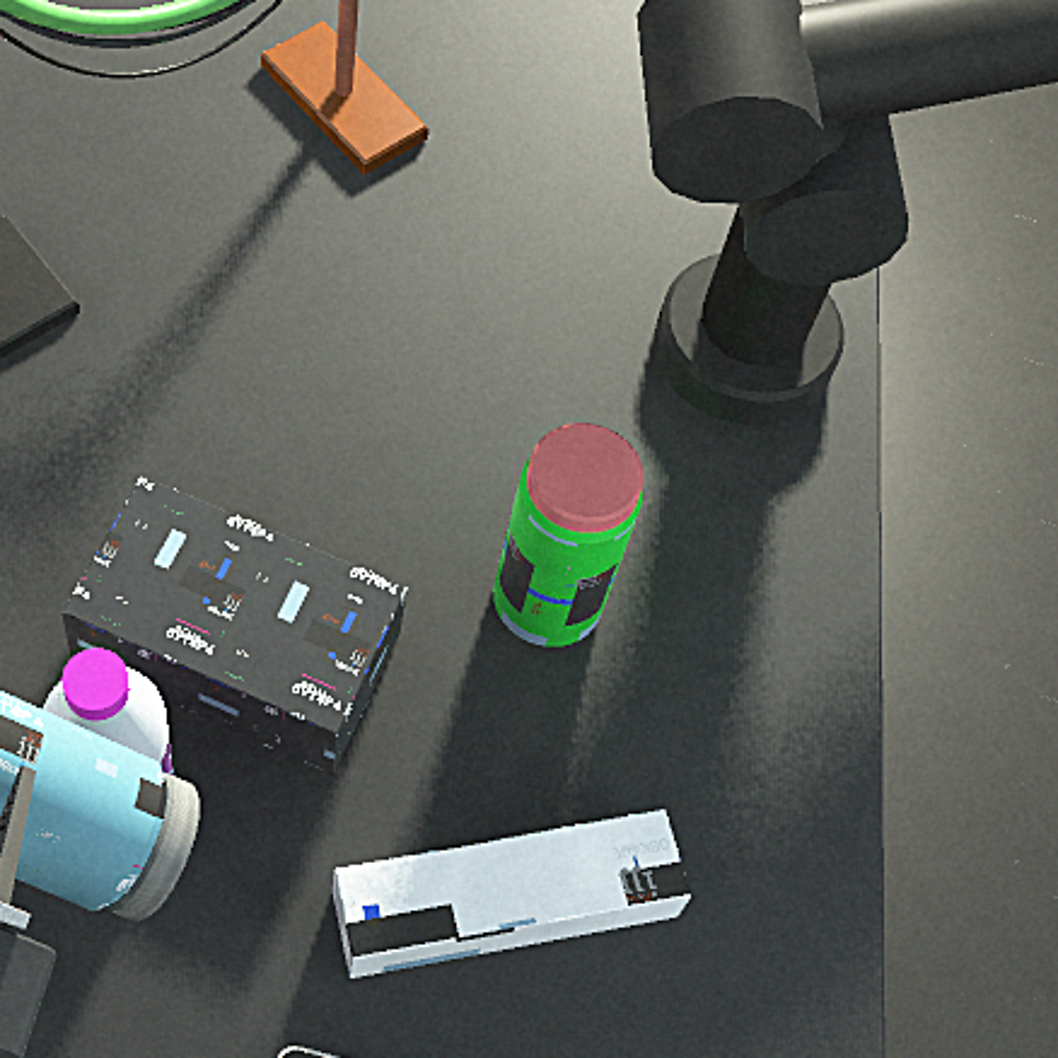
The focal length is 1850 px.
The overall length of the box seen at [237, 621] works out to 165 mm.
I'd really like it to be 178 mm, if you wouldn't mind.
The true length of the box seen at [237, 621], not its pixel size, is 165 mm.
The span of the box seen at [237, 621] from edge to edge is 105 mm.
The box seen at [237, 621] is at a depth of 980 mm.
